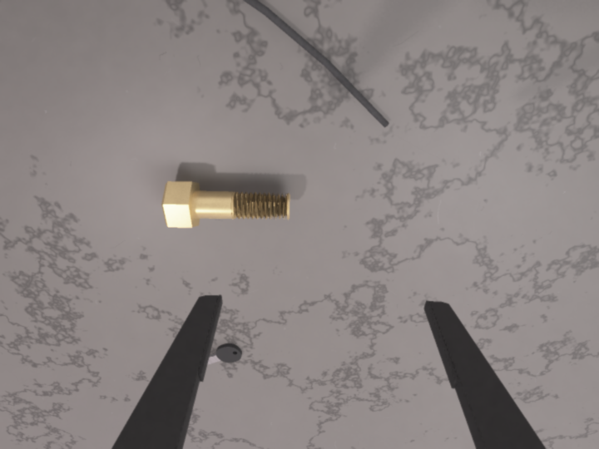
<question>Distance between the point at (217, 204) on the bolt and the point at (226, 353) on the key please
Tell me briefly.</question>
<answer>15.1 centimeters or so.</answer>
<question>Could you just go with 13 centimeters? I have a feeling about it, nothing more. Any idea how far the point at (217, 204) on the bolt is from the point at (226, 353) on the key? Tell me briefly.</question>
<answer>About 15.1 centimeters, straight-line.</answer>
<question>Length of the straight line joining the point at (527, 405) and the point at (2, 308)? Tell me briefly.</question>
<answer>They're about 45.2 centimeters apart.</answer>
